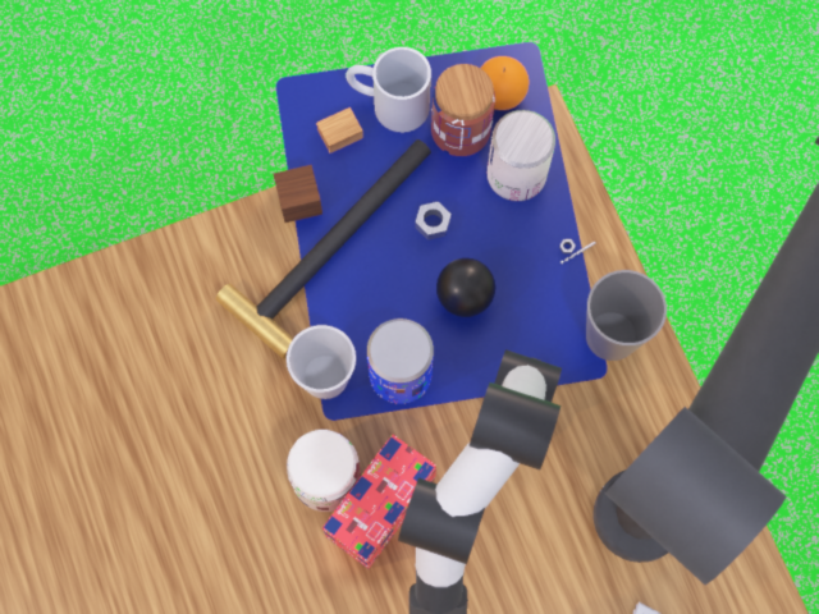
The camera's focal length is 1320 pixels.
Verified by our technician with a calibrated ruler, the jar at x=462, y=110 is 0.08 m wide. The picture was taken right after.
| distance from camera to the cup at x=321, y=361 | 1.76 m |
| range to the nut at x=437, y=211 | 1.81 m |
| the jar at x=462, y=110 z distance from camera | 1.73 m |
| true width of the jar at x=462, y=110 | 0.08 m |
